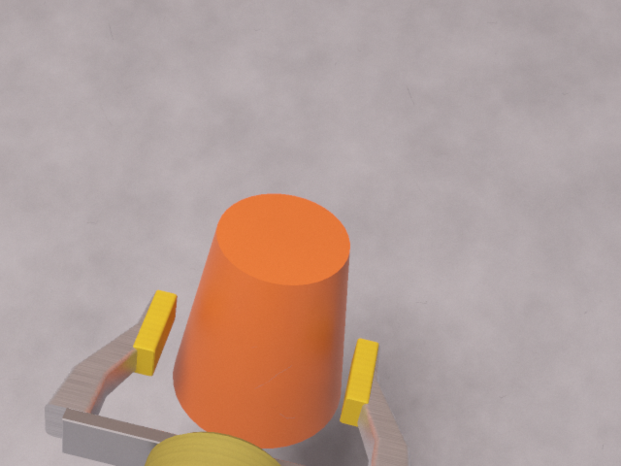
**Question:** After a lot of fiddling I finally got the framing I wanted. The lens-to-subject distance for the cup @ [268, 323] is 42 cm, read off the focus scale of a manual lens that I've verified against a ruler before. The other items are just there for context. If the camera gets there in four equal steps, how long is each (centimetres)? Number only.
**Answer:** 10.5

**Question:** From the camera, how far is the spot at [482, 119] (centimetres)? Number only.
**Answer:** 78.7

